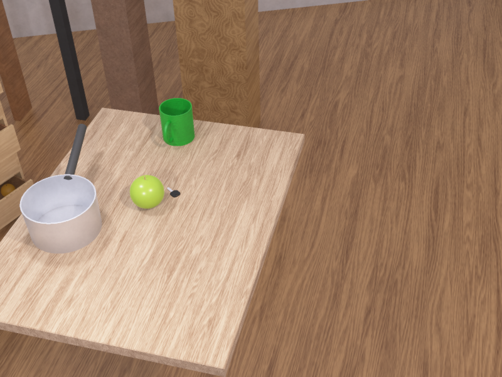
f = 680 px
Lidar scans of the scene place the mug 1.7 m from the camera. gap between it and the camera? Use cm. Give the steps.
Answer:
Depth = 170.0 cm, as given
There's nothing to calculate: the depth is 170.0 cm.
